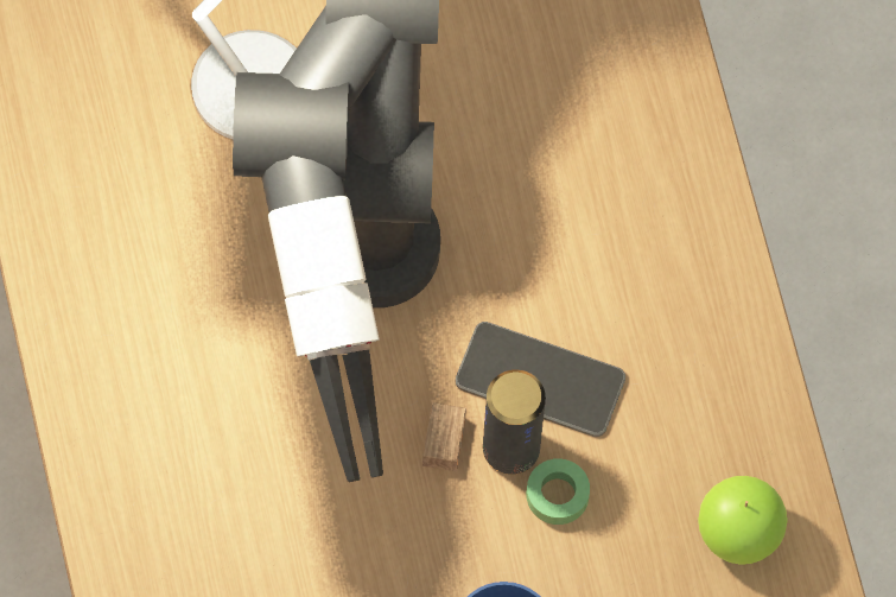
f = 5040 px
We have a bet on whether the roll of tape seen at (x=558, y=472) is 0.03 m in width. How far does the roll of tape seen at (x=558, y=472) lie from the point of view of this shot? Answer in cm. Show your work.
Real span: about 5.6 cm
Opposite edges: (527, 491), (589, 491)
Span in the image = 589 - 527 = 62 px
Distance = focal length * real span / span in the image = 5040 * 5.6 / 62 = 455.2 cm
